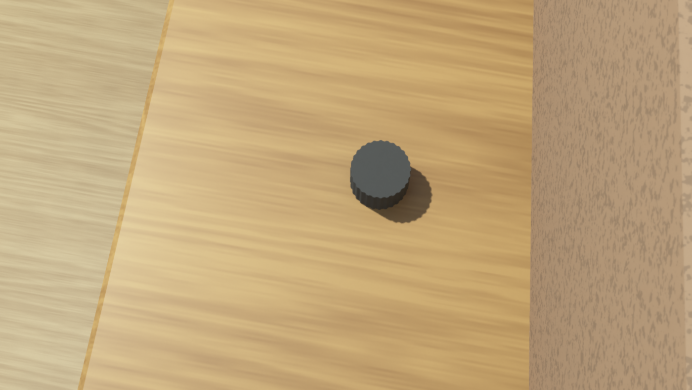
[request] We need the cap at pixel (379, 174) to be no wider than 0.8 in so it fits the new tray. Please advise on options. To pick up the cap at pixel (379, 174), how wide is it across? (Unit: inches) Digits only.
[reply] 0.7
